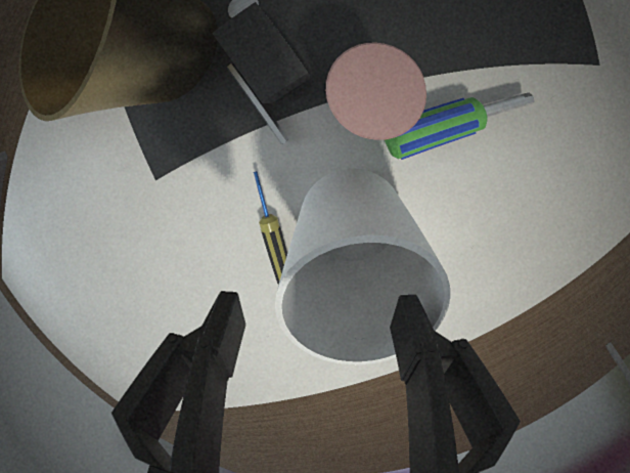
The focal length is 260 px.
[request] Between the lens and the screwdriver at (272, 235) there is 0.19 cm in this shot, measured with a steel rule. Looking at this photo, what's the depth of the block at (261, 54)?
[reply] Roughly 0.12 meters.
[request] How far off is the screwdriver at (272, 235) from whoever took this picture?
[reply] That 0.19 cm doesn't fit this picture. I'd estimate 0.19 meters.
